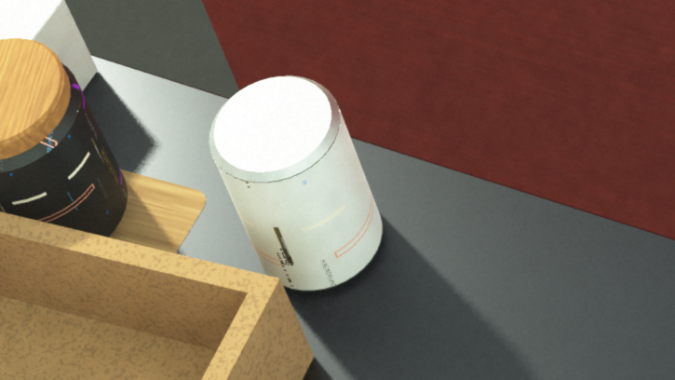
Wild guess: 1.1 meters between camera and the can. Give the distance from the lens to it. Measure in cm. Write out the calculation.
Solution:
Physical size ≈ 7.2 cm
Endpoints: (236, 210), (356, 157)
Size in the image = √((356 - 236)² + (210 - 157)²) = 131 px
Focal length ≈ 2790 px
Depth = focal length × physical size / size in the image = 2790 × 7.2 / 131 = 153.3 cm
